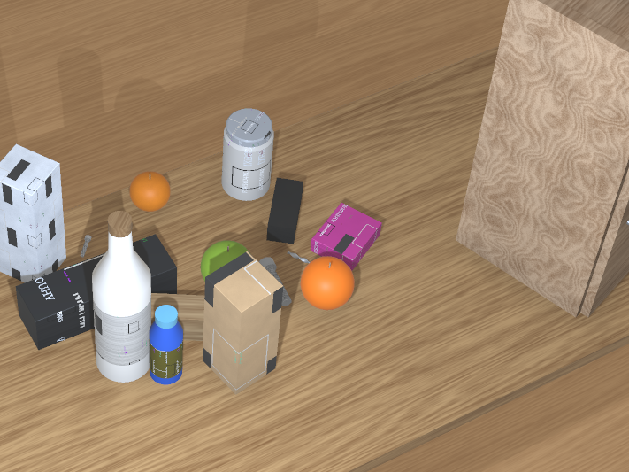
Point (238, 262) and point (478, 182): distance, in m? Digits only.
0.4
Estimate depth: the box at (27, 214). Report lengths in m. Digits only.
2.19
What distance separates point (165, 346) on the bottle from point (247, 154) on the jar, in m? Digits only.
0.35
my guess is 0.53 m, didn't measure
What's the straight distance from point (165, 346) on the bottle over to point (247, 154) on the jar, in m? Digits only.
0.35
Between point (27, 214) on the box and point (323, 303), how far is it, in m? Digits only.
0.43
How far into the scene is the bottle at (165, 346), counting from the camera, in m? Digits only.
2.15
